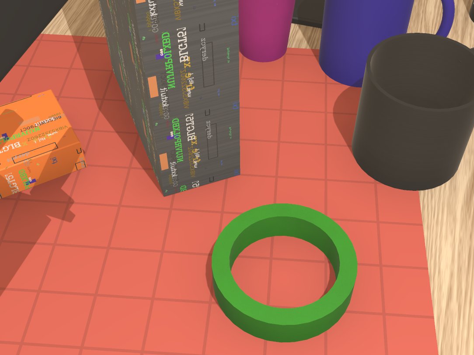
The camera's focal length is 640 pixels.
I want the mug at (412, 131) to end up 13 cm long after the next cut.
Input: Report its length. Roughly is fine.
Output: Around 12 cm.
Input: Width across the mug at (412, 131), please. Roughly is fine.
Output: Around 9 cm.
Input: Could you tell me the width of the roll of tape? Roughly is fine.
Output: Around 10 cm.
